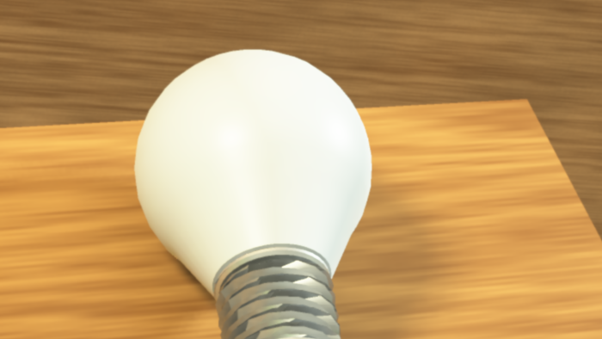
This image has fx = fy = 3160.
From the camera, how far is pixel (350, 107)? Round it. Around 0.45 meters.
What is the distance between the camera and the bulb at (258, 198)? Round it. Around 0.44 meters.
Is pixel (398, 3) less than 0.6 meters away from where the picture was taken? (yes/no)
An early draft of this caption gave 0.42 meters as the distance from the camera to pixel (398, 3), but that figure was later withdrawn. No.
